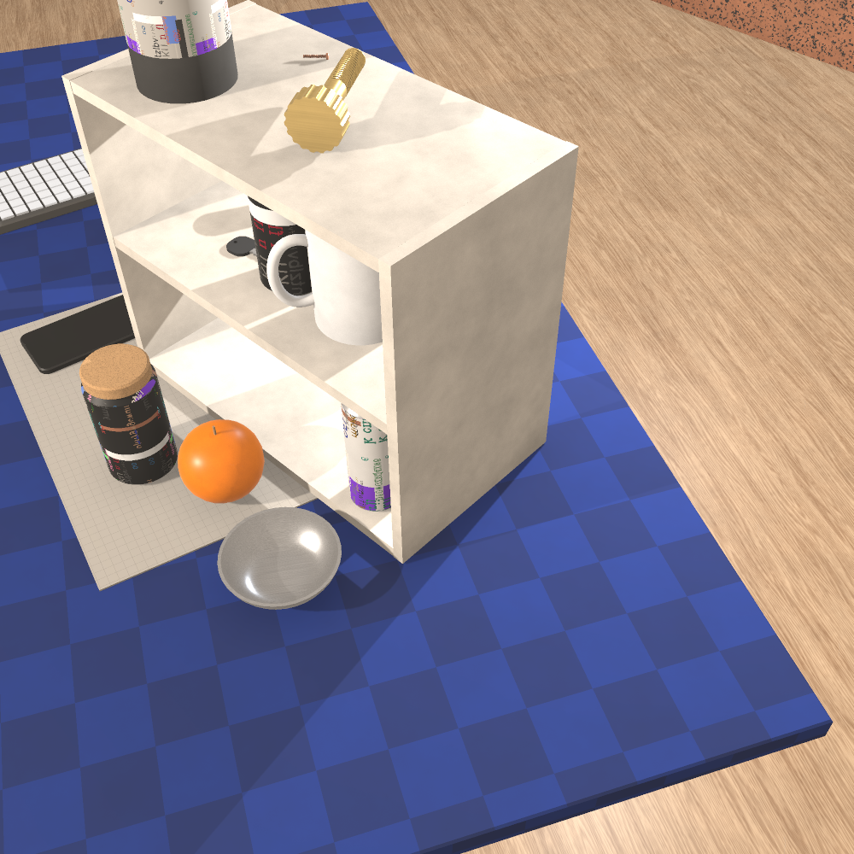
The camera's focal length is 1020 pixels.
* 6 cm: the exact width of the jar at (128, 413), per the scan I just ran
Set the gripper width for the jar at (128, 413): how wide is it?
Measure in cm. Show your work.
Real size ≈ 6.0 cm (as stated)
There's nothing to calculate: the width is 6.0 cm.
